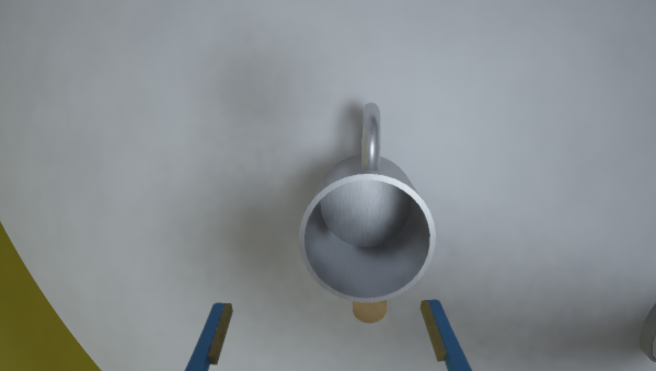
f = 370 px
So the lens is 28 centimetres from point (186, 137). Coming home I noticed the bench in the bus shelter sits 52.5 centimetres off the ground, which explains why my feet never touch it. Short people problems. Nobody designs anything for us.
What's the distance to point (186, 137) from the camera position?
The answer is 28 centimetres.
